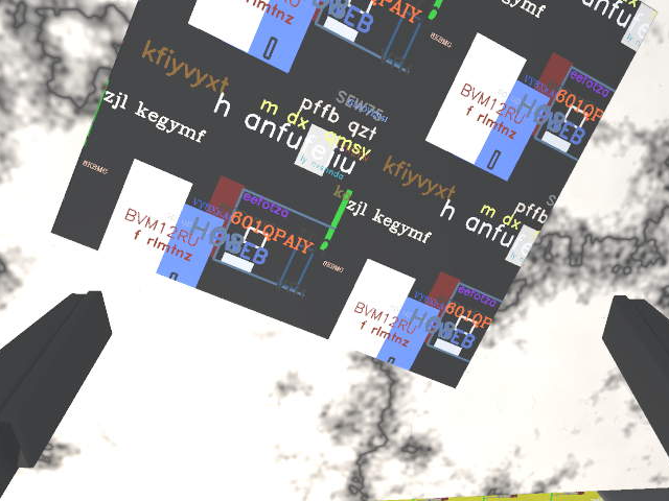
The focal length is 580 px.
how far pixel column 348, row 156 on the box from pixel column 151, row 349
7.2 inches.
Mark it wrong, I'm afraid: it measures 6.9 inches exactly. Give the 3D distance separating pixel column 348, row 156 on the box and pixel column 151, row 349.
6.9 inches.
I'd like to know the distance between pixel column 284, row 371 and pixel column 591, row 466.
8.4 inches.
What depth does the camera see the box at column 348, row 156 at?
8.7 inches.
